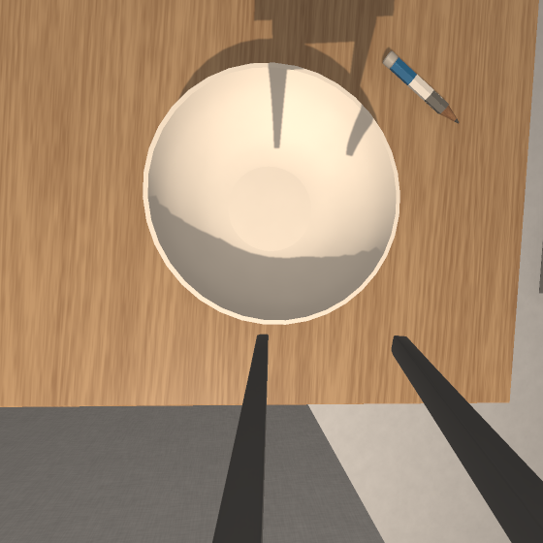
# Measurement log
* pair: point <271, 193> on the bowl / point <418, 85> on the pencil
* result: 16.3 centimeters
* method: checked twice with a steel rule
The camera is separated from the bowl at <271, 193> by 23 centimeters.
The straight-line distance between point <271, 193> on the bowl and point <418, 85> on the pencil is 16.3 centimeters.
